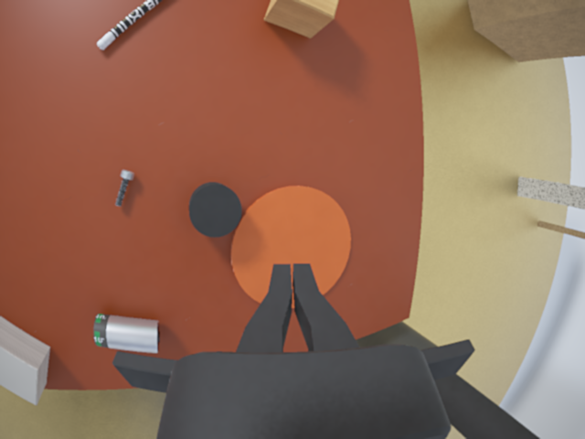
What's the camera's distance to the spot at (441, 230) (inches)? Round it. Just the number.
48
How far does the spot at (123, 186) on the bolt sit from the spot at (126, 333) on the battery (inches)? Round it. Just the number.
4
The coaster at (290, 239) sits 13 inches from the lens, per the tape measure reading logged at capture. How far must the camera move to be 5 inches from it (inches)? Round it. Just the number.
8
